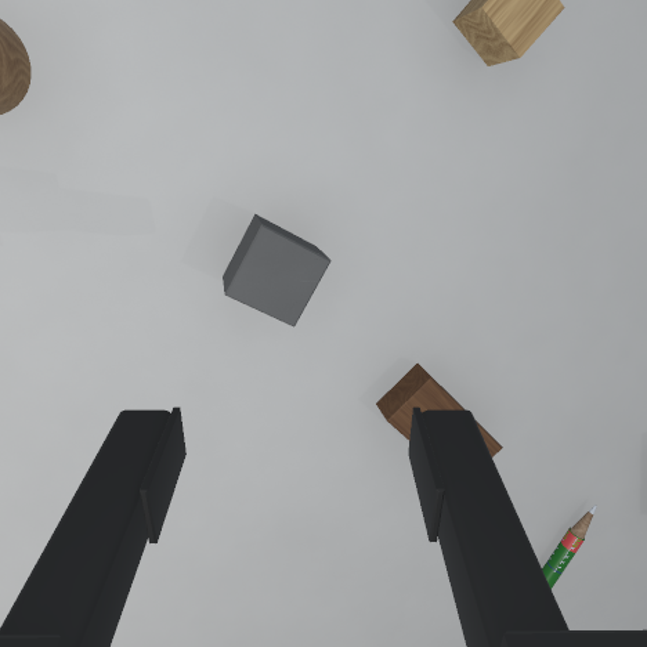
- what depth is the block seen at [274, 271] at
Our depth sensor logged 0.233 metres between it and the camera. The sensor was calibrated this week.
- The depth is 0.233 metres.
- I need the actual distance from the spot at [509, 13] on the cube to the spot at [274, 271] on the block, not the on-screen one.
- It comes to 0.157 metres.
